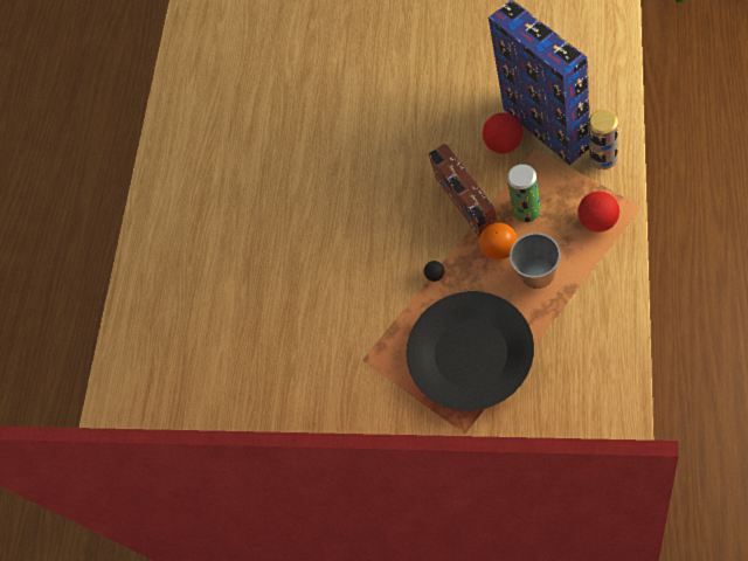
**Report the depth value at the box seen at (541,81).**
6.1 feet.

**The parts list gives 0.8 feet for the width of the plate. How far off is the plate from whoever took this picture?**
6.6 feet.

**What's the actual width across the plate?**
0.8 feet.

